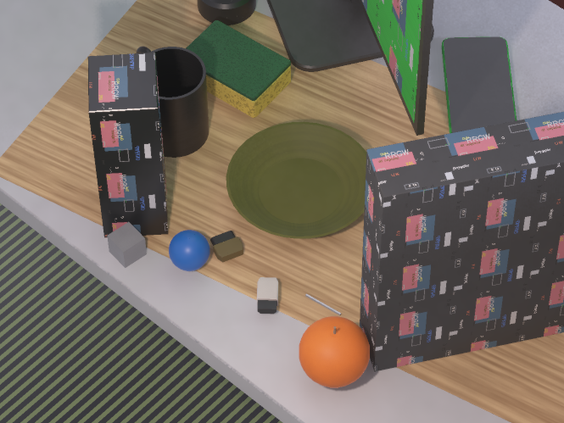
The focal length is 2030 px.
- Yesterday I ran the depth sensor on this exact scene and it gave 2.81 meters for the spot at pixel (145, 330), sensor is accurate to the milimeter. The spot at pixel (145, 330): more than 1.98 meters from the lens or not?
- Yes.
